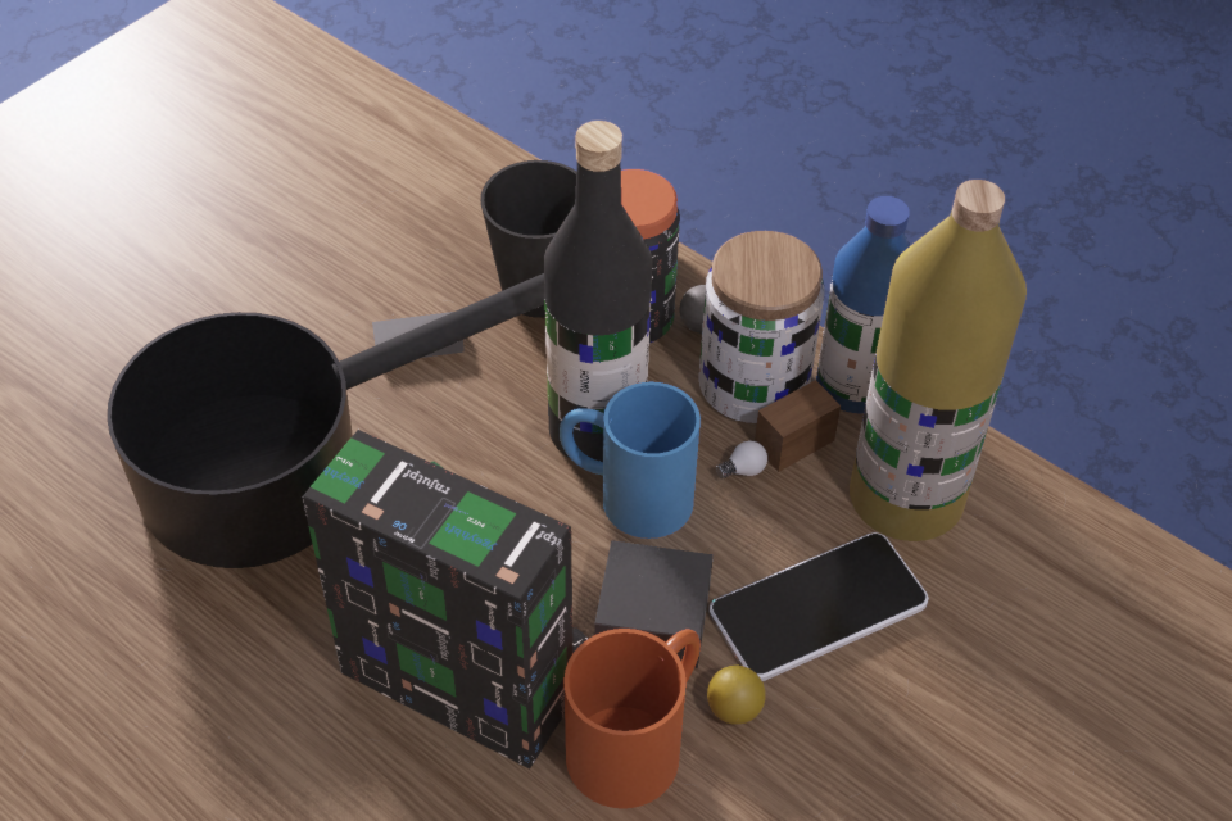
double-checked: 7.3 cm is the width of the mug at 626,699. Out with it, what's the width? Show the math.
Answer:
Real size = 7.3 cm (given)
So the width is 7.3 cm.
